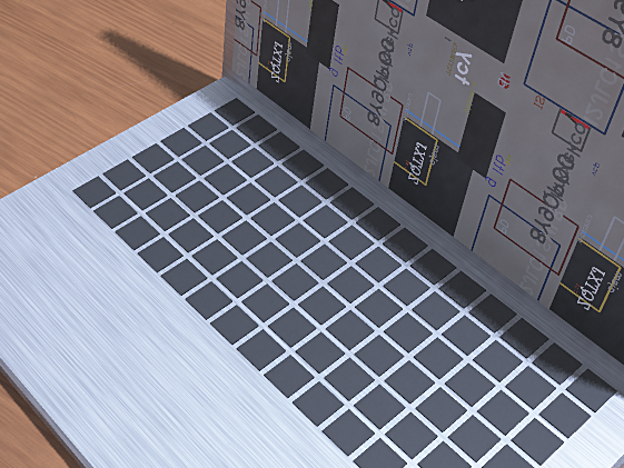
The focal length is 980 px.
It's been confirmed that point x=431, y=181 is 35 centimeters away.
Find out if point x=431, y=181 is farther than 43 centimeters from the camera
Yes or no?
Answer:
no
